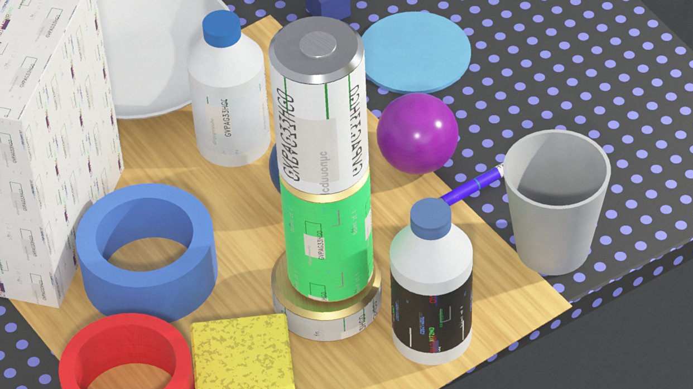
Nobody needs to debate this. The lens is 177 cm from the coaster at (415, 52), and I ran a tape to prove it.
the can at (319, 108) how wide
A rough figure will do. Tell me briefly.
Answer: 6 cm
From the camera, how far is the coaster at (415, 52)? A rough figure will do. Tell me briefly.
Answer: It's 177 cm away.
